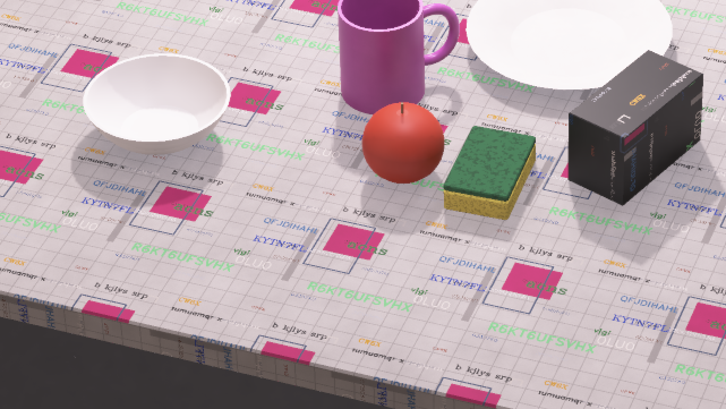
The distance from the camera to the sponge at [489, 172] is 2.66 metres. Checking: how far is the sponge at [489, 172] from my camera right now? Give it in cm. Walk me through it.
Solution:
Distance from the camera = 266.0 cm (given)
Answer: 266.0 cm
